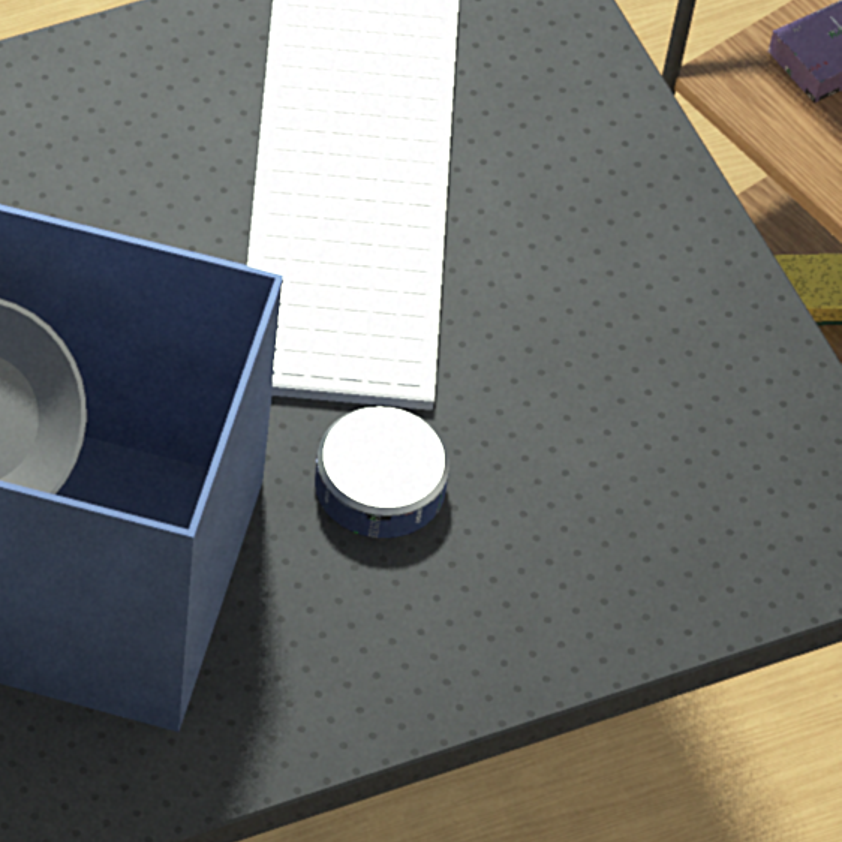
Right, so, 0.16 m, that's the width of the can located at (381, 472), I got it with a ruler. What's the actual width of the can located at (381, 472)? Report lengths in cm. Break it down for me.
Physical size = 16.0 cm (as stated)
There's nothing to calculate: the width is 16.0 cm.
